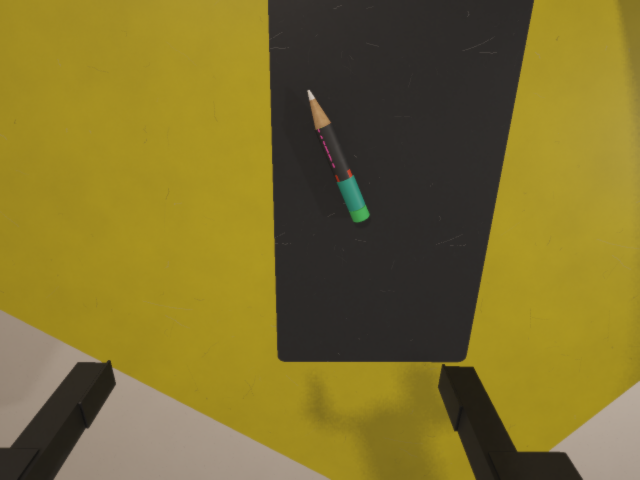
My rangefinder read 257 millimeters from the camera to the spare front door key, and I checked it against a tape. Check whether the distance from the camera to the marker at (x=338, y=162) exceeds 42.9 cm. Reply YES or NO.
NO.
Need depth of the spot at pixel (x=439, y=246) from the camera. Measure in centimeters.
About 37.7 cm.
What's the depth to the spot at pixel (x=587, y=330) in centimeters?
About 41.6 cm.
